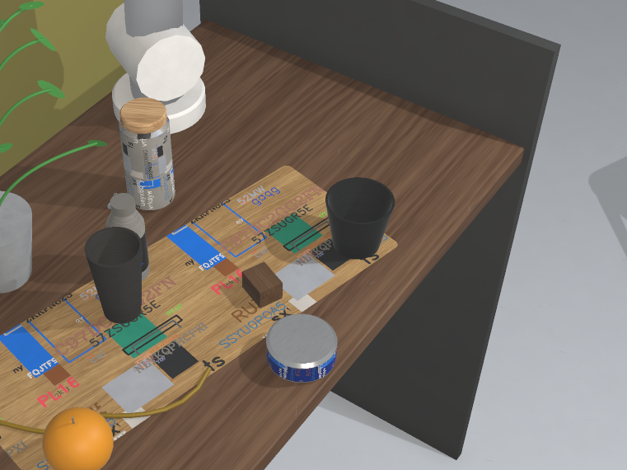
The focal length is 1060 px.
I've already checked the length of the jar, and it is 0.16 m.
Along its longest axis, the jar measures 0.16 m.
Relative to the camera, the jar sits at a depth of 1.43 m.
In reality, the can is 0.08 m wide.
